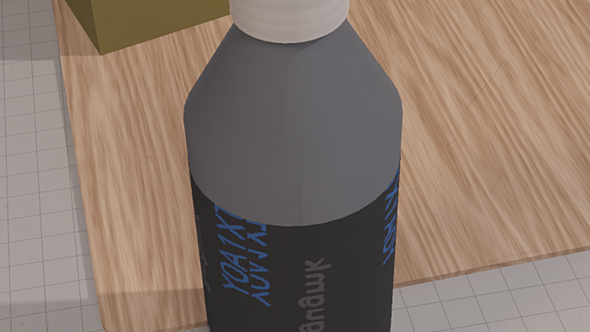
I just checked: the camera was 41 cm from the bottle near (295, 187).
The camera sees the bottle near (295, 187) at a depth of 41 cm.
